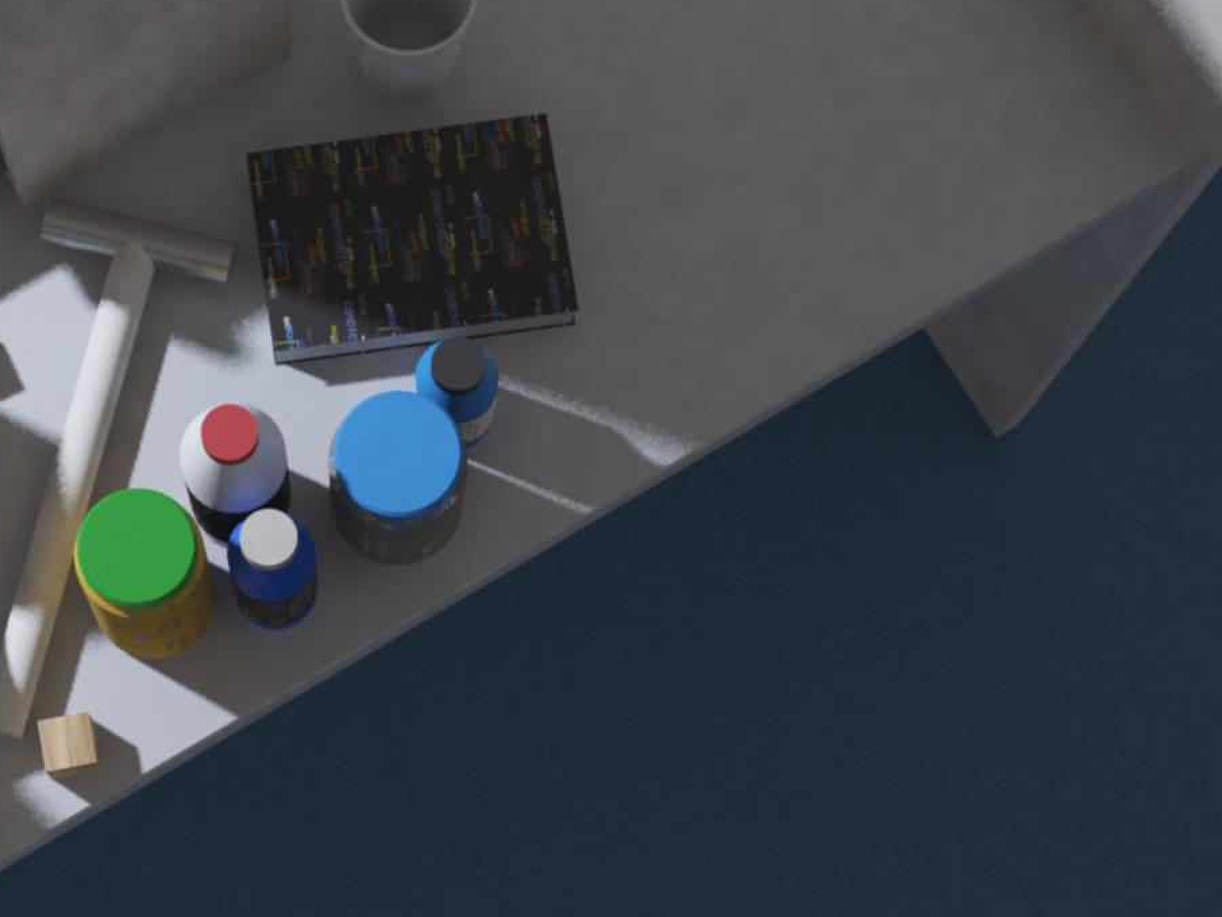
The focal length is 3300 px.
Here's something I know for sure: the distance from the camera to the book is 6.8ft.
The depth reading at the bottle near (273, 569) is 6.3ft.
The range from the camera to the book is 6.8ft.
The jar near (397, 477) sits 6.3ft from the camera.
